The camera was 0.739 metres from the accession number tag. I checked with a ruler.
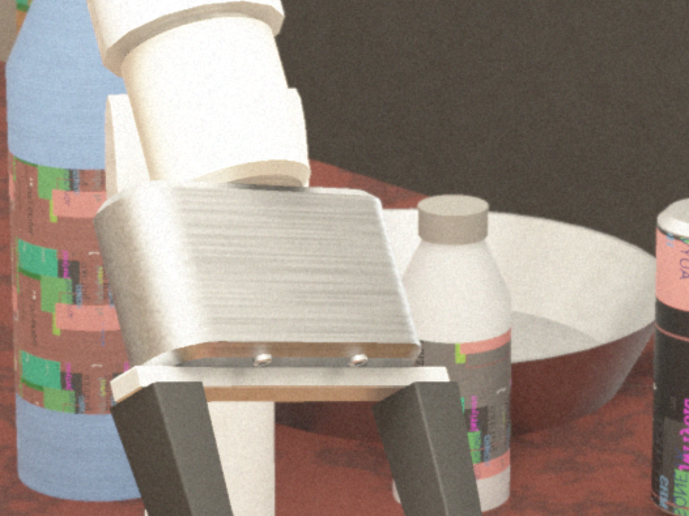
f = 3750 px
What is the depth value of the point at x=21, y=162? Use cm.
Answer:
About 160 cm.
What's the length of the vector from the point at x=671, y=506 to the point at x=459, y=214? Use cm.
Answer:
About 16 cm.
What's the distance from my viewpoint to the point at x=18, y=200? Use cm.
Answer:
About 161 cm.
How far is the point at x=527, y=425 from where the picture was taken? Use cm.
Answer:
About 170 cm.
